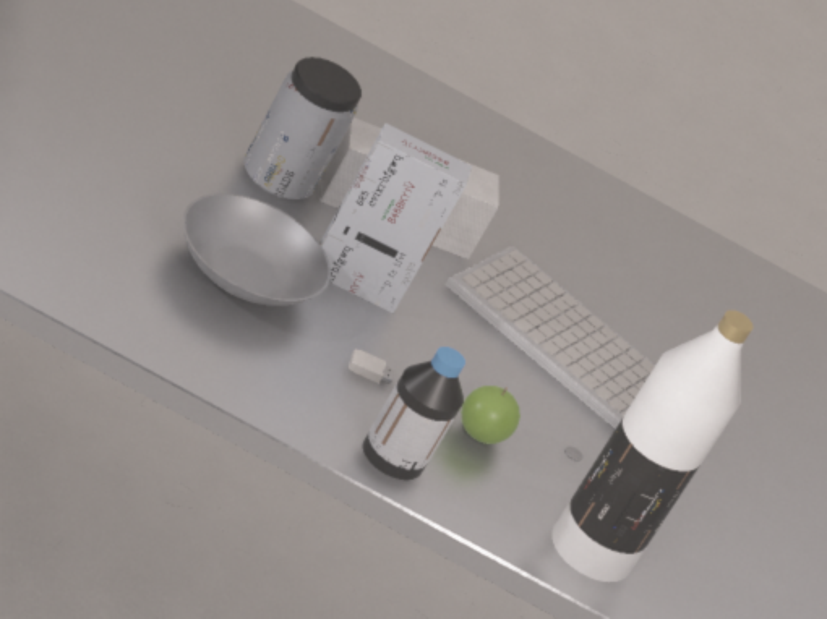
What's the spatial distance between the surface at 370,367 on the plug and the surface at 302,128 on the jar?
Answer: roughly 0.29 m
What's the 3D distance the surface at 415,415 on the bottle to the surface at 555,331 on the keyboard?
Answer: roughly 0.37 m
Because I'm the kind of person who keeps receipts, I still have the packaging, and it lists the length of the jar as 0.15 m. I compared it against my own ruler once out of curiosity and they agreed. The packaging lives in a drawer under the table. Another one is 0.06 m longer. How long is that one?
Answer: 0.21 m
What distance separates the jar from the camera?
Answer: roughly 3.36 m
